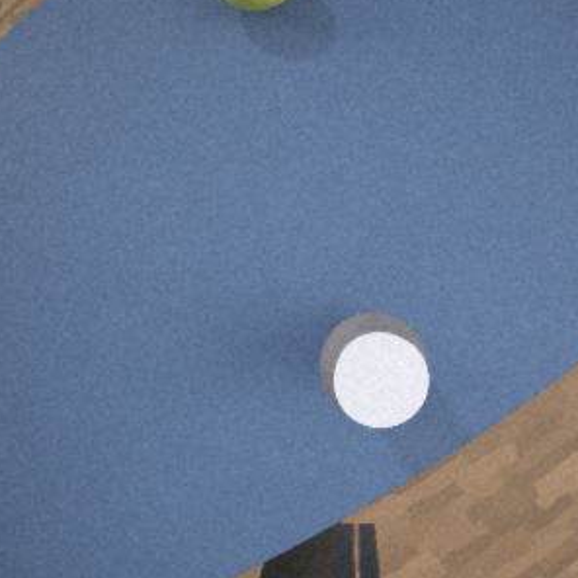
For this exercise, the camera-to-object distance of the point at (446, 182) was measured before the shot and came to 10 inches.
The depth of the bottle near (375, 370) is 5 inches.
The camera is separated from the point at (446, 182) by 10 inches.
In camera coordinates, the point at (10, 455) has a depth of 11 inches.
